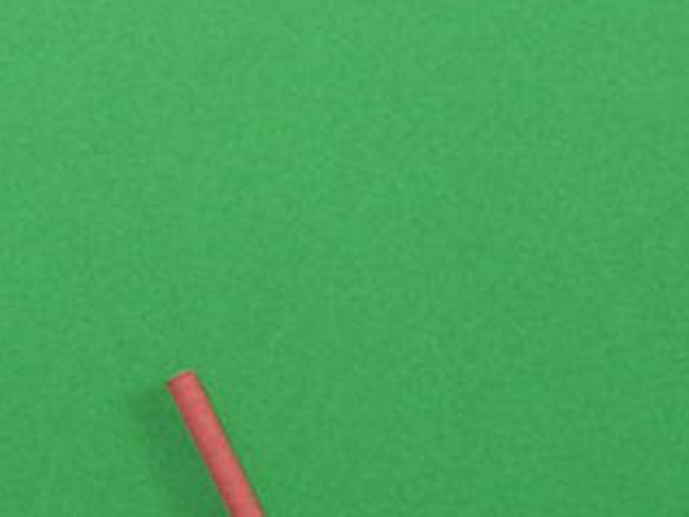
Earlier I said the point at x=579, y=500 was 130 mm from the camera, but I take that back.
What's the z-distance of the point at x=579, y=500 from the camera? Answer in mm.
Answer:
Depth: 127 mm.
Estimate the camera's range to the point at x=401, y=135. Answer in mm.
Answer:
I'd estimate 119 mm.
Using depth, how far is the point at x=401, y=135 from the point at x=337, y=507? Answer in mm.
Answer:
Around 55 mm.
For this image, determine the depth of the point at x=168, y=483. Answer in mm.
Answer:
119 mm or so.
